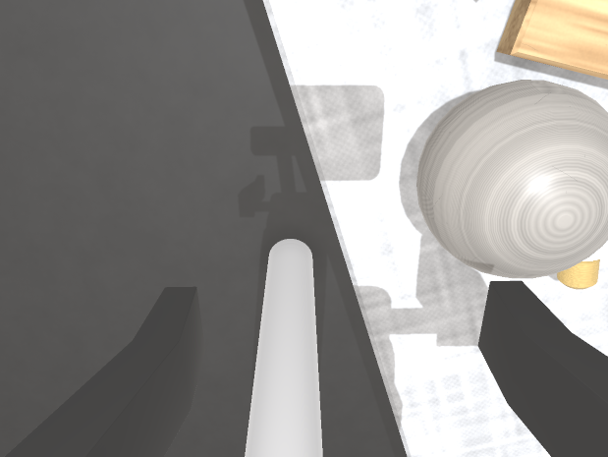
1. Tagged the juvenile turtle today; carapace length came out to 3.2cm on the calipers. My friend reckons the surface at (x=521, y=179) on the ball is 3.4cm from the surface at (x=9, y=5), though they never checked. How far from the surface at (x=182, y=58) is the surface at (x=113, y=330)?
60.8cm
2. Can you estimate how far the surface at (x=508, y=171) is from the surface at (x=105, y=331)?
109.4cm
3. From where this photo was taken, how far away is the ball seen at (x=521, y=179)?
11.5cm
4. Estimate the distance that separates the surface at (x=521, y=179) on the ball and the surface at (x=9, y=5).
92.9cm
